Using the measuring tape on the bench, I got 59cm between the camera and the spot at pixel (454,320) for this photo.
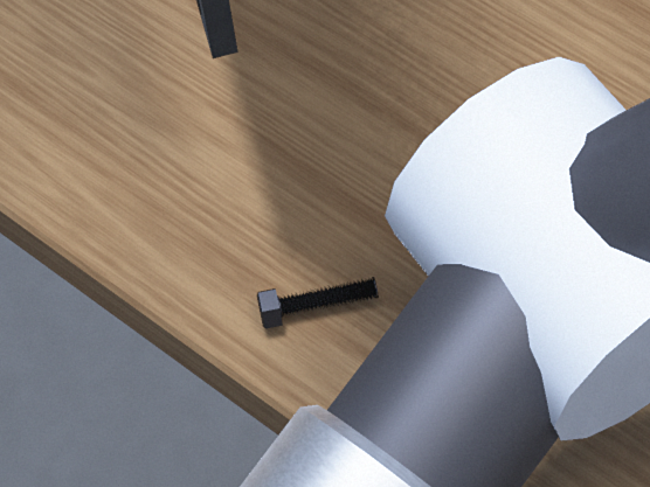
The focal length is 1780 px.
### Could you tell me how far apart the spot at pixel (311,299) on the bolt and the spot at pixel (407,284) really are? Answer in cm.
Approx. 4.9cm

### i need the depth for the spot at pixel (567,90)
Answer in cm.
Approx. 60.7cm

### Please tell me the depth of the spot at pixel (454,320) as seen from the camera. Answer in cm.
59cm

